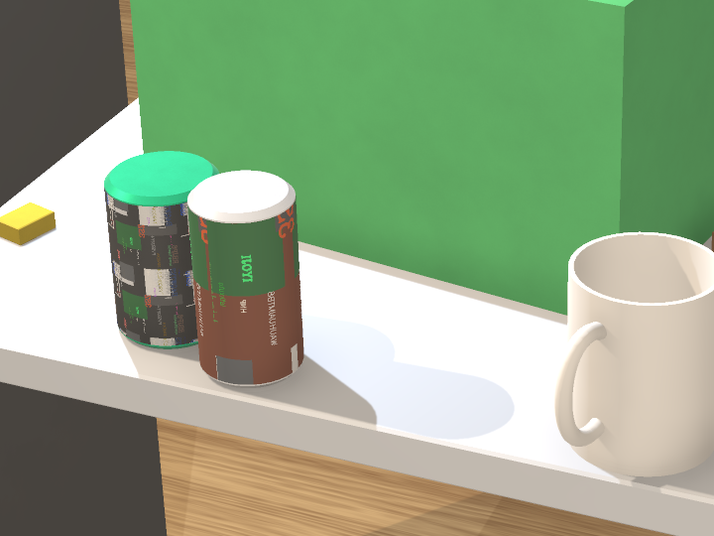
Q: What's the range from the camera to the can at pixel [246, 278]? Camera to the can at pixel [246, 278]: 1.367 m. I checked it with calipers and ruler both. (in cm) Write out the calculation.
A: Depth ~ 136.7 cm, as given
Answer: 136.7 cm
